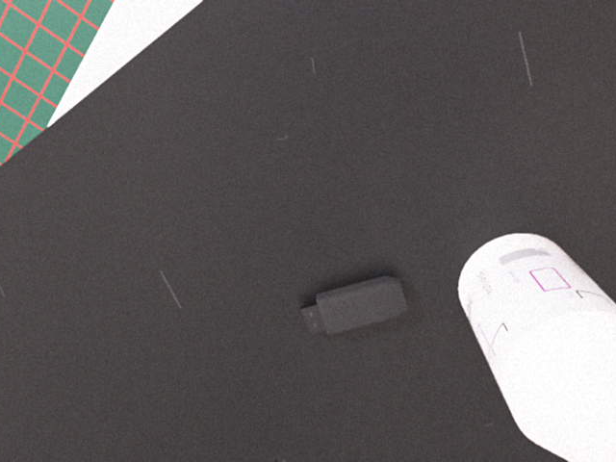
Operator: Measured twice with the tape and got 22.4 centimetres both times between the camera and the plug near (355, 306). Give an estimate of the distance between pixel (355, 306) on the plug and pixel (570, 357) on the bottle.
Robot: It comes to 9.1 centimetres.
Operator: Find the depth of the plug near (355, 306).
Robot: It's 22.4 centimetres, as stated.
